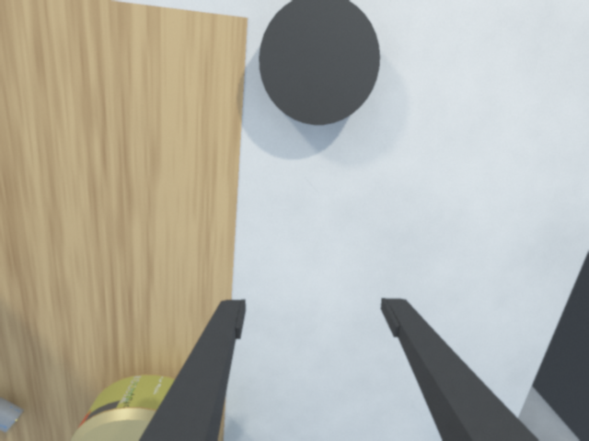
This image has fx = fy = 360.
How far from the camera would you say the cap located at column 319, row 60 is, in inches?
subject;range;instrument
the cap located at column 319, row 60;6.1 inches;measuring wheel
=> 6.1
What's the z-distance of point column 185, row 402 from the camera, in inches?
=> 2.8
